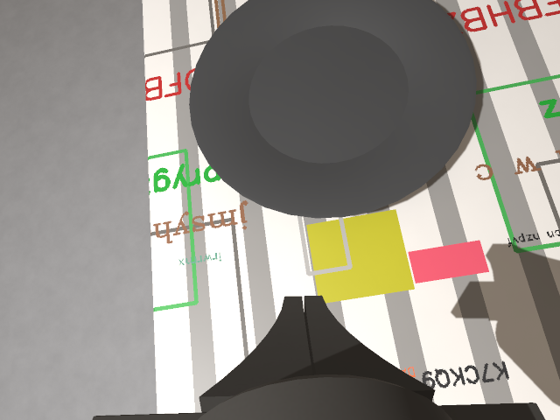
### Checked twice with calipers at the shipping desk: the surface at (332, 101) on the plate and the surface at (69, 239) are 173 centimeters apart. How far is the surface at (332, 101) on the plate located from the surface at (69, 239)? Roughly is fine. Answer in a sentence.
It comes to 173 centimeters.

